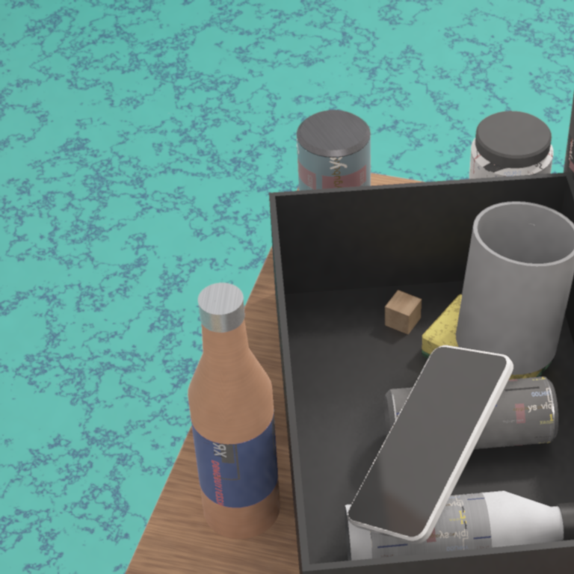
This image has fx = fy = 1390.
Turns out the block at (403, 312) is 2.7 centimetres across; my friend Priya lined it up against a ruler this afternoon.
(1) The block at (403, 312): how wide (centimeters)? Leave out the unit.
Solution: 2.7
